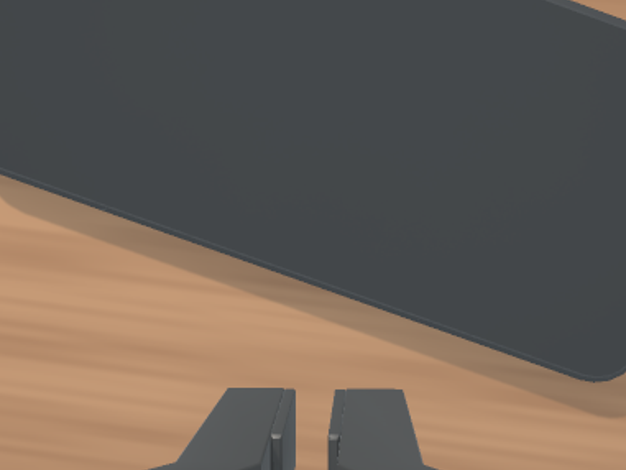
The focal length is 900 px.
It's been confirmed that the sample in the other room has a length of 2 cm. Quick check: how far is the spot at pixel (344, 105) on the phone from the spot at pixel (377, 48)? approx. 1.4 cm
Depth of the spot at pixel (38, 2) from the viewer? approx. 19.1 cm
